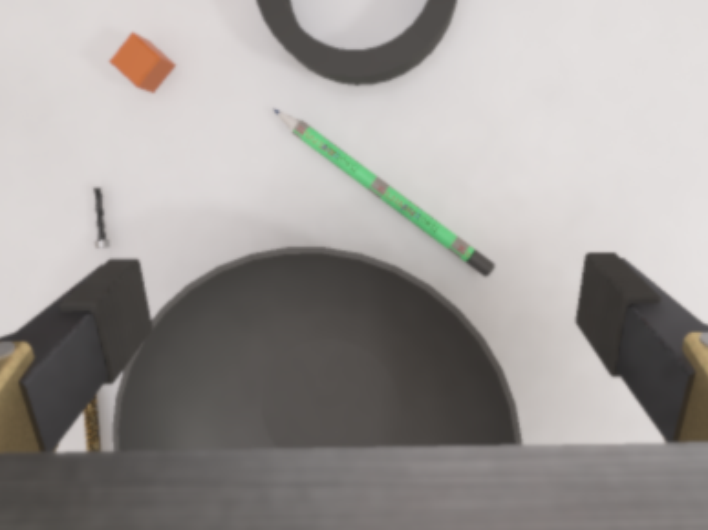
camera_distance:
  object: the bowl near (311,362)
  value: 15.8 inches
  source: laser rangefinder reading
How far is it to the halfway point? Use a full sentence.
That comes to 7.9 inches.

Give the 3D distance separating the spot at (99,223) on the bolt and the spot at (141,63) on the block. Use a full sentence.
The straight-line distance between the spot at (99,223) on the bolt and the spot at (141,63) on the block is 4.7 inches.

